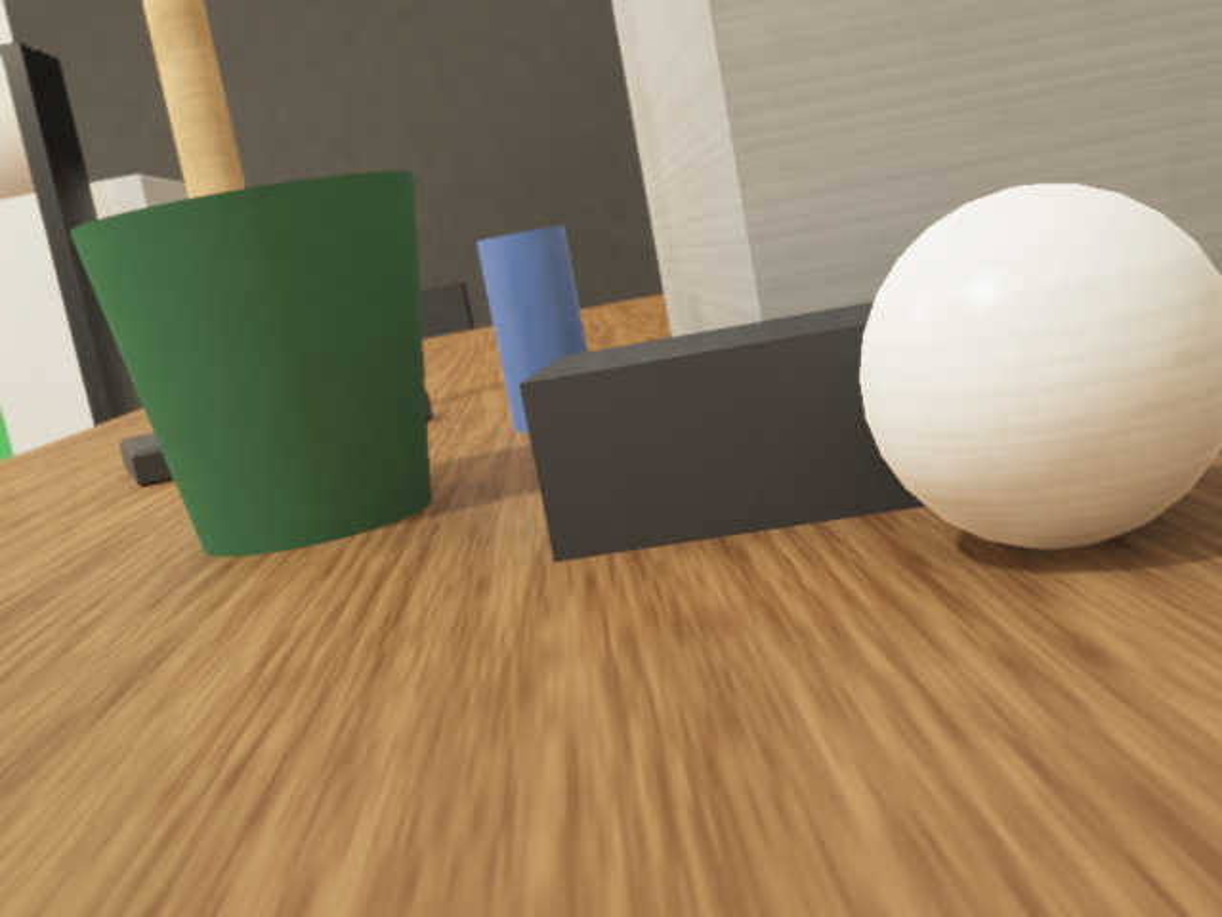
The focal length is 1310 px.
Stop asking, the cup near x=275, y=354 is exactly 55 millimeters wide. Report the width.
The cup near x=275, y=354 has a width of 55 millimeters.
